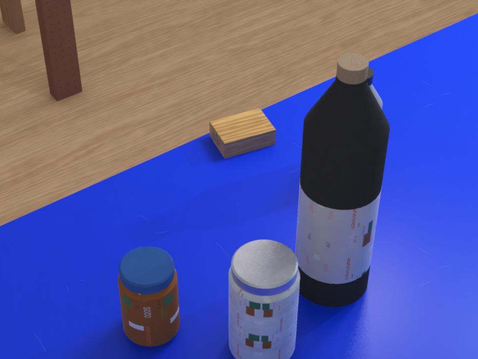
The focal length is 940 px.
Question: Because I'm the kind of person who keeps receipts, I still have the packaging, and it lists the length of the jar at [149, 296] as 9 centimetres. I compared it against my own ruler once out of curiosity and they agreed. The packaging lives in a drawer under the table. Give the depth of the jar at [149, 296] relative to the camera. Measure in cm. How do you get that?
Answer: Physical size ≈ 9.0 cm (your figure)
Edge pixels: (144, 247), (153, 346)
Size in pixels = √((153 − 144)² + (346 − 247)²) = 99 px
Distance from the camera = focal length × physical size ÷ size in pixels = 940 × 9.0 ÷ 99 = 85.5 cm
